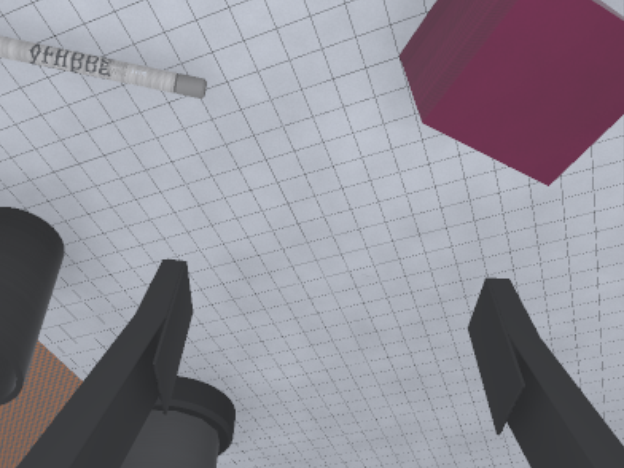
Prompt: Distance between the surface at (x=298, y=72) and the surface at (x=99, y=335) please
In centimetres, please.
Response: I'd say 22.1 centimetres.

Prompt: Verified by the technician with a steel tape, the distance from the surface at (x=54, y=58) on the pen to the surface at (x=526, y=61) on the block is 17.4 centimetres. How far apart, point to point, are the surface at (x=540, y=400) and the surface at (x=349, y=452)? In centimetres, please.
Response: 34.3 centimetres

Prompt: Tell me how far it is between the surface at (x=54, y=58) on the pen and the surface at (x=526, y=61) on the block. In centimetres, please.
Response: That's given as 17.4 centimetres.

